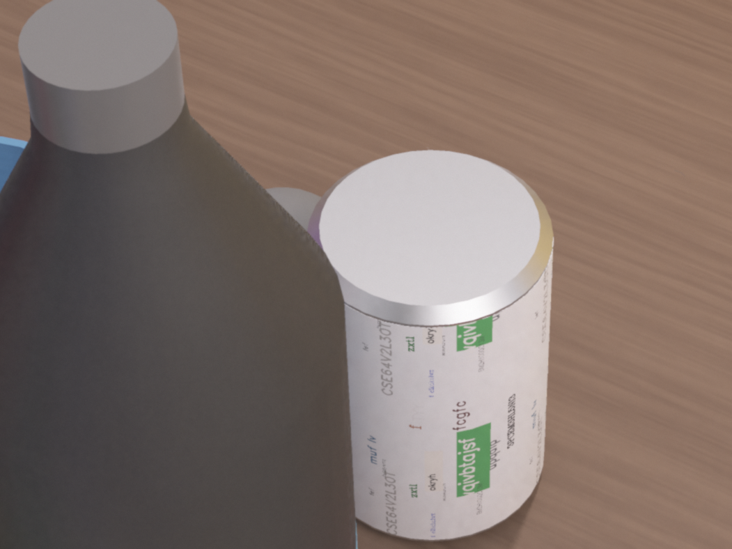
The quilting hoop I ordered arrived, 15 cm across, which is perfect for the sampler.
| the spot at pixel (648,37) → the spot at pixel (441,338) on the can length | 29 cm. |
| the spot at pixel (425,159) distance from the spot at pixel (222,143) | 19 cm. |
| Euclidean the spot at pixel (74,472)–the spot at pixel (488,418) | 25 cm. |
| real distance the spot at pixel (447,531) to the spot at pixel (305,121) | 21 cm. |
